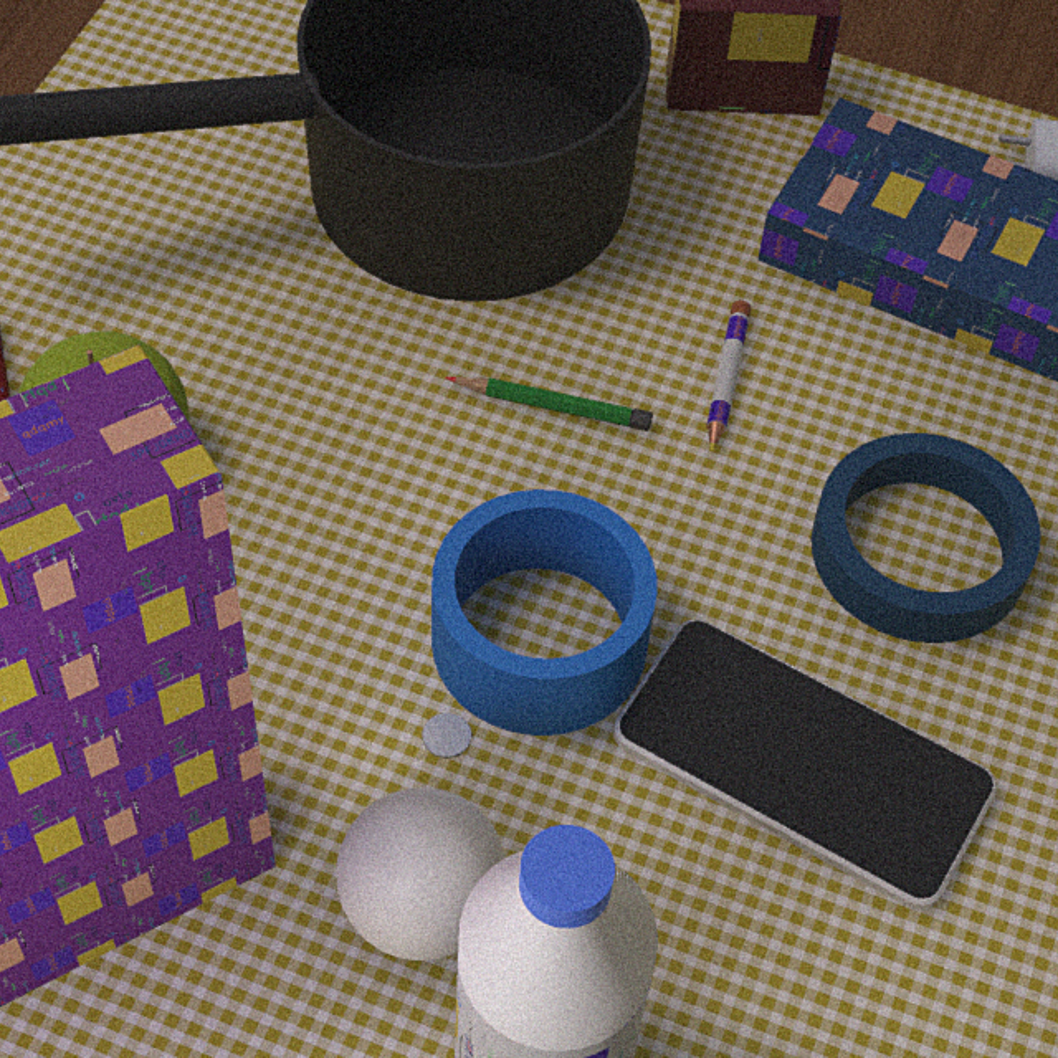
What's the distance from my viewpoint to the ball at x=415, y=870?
Approx. 76.6 cm
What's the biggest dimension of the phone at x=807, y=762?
Approx. 15.1 cm
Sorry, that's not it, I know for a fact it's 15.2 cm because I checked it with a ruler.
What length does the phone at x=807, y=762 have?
15.2 cm
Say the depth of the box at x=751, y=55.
Approx. 106.2 cm
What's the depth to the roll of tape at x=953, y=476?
Approx. 94.9 cm
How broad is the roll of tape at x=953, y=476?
Approx. 9.8 cm
